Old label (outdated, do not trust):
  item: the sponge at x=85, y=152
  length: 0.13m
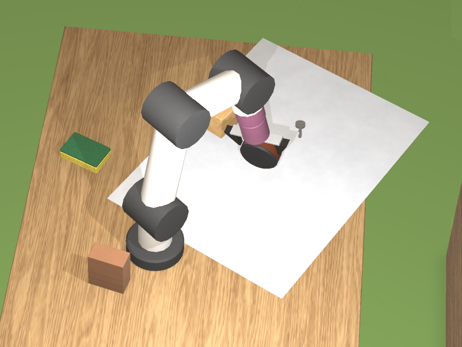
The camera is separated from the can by 3.61m.
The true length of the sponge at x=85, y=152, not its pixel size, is 0.1m.
